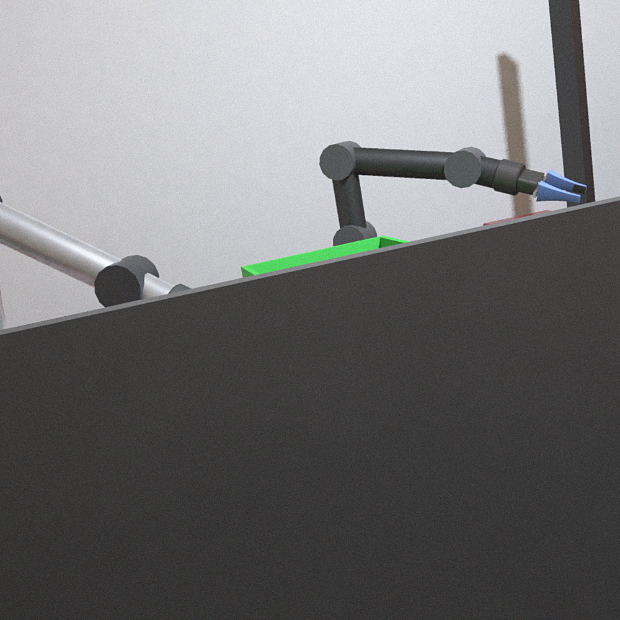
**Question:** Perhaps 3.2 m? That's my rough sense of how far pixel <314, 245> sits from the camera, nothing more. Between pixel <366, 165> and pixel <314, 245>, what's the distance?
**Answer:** 2.129 m.

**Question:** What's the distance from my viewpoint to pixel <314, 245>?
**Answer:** 3.764 m.

